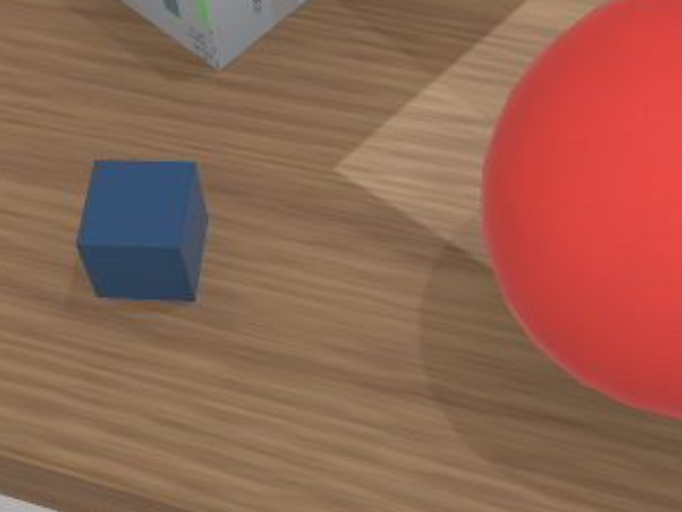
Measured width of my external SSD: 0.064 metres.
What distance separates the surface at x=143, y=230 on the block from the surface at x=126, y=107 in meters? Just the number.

0.057

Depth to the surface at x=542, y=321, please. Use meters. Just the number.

0.223

